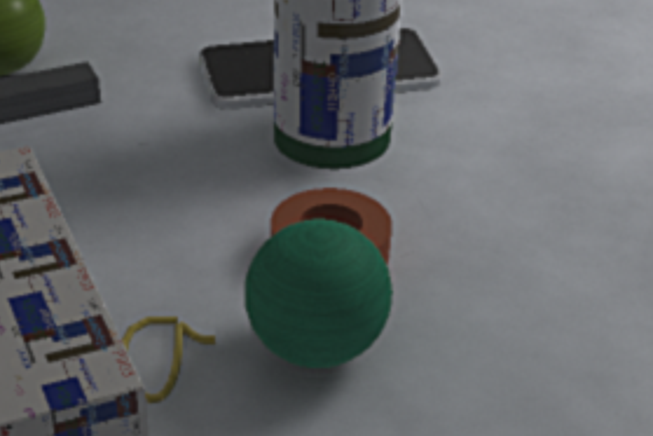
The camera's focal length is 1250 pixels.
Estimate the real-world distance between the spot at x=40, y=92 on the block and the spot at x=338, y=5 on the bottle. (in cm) 19.6
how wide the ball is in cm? 6.4
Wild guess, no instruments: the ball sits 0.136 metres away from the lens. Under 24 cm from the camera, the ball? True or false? False.
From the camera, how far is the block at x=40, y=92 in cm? 73.2
